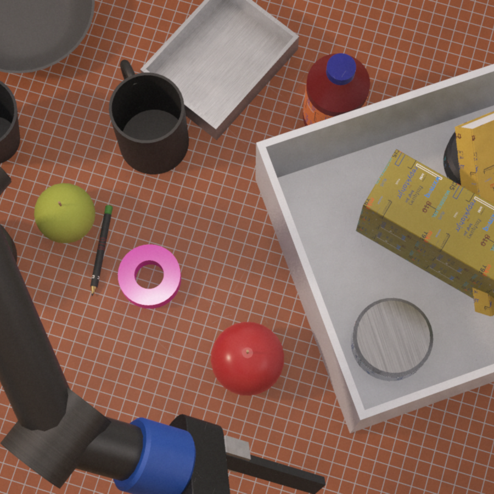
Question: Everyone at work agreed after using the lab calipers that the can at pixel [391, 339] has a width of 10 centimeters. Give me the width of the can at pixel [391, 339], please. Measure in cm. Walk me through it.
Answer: Actual size = 10.0 cm (your figure)
No estimate is needed, so the answer is 10.0 cm.
